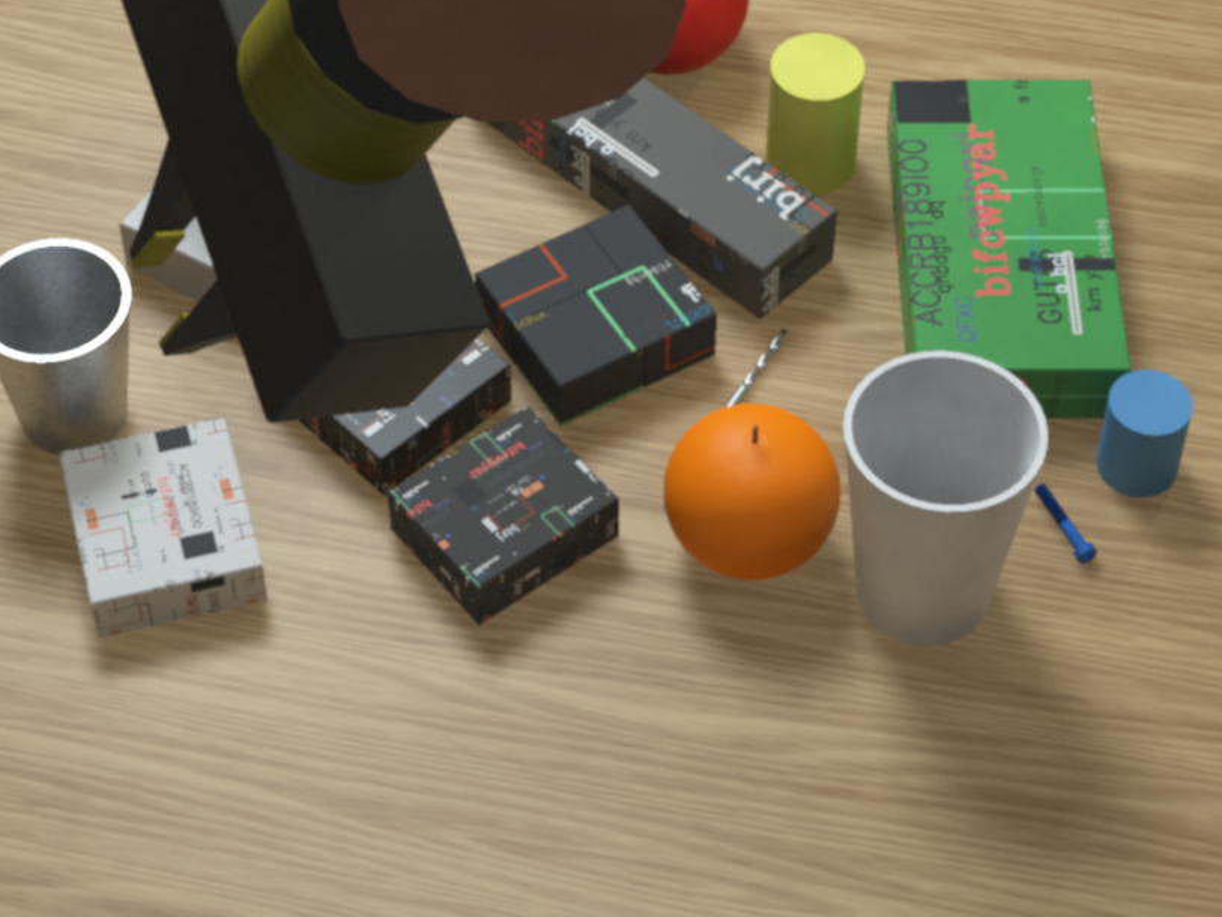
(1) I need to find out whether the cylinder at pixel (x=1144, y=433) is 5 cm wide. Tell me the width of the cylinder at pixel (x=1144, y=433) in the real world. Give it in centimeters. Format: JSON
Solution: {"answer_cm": 3}
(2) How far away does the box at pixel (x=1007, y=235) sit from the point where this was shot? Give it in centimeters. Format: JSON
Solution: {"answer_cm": 141}
